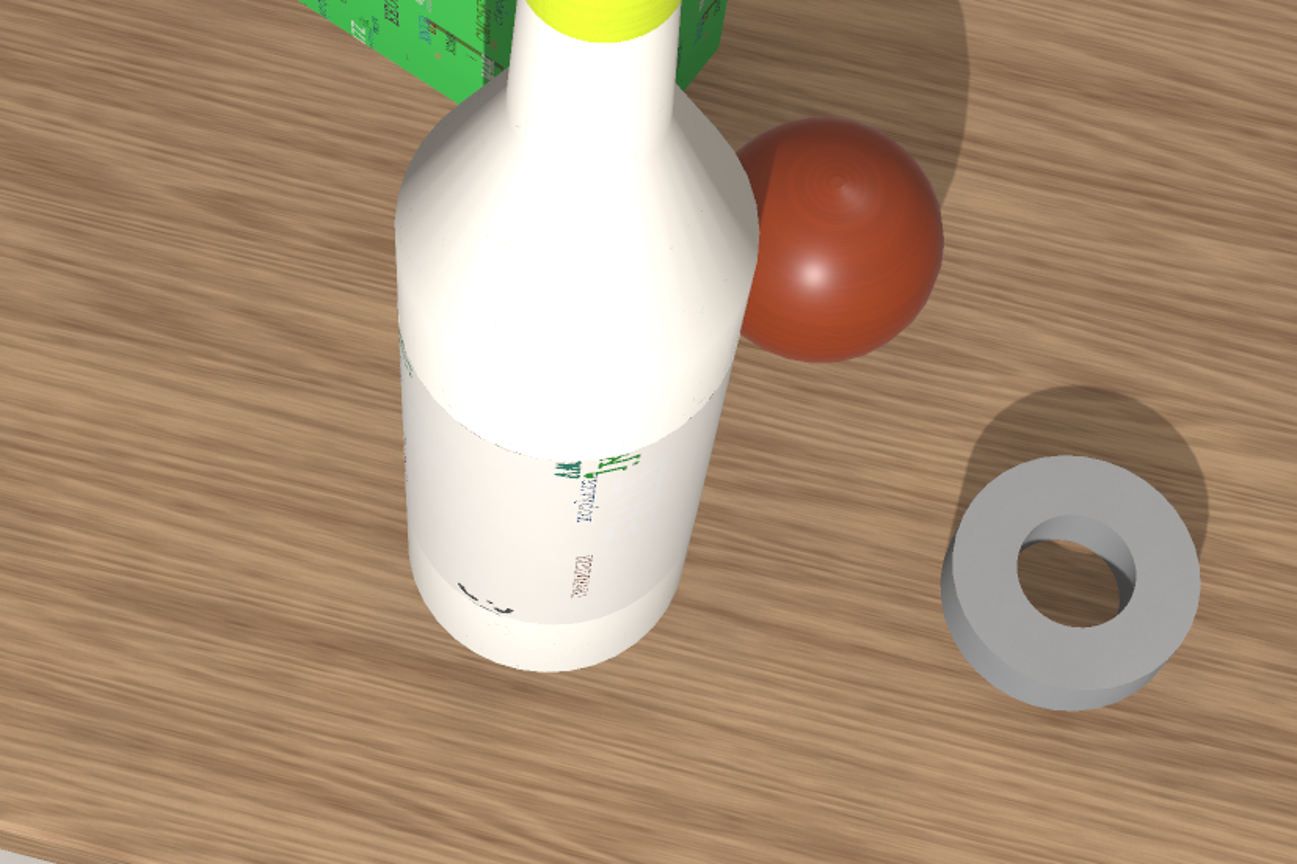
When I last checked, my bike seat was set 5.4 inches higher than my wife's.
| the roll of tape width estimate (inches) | 2.6 |
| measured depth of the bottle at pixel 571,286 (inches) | 20.5 |
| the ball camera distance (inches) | 27.3 |
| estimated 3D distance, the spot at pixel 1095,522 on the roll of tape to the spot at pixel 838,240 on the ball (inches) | 4.2 |
